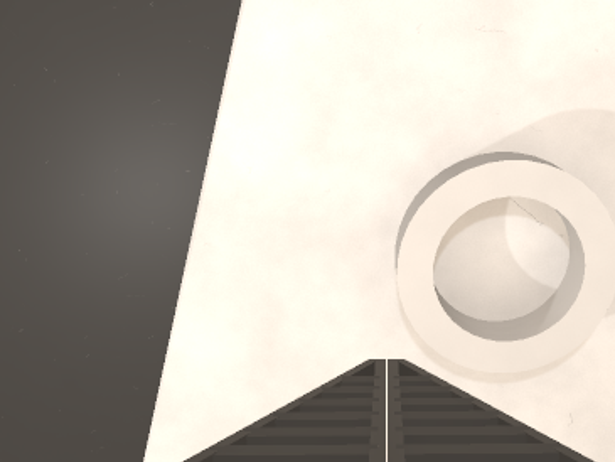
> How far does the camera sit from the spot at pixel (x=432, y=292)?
30.4 centimeters
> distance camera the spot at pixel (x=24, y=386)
118.7 centimeters
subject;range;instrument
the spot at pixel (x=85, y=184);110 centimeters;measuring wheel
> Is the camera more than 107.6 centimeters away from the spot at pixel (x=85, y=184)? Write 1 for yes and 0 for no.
1
